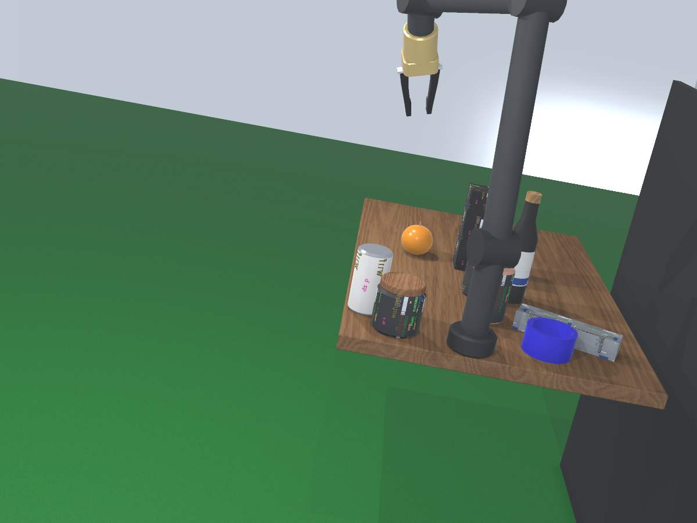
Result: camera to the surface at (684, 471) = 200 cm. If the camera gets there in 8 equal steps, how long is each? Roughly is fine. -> 25 cm
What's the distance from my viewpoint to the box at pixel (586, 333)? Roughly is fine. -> 190 cm
